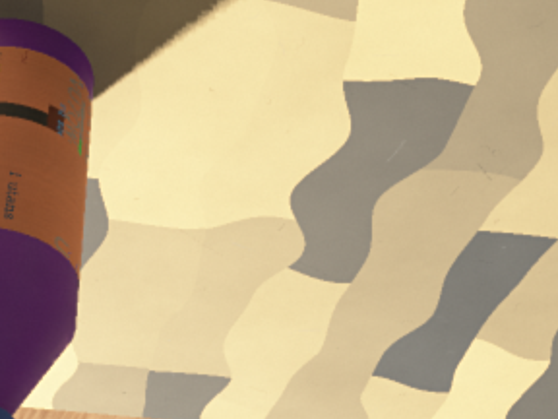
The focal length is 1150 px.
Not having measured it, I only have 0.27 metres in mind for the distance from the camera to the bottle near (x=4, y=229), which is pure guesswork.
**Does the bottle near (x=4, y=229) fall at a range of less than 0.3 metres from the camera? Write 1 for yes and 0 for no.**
0

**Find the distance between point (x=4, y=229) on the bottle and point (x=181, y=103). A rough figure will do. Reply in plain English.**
My estimate is 0.12 metres.

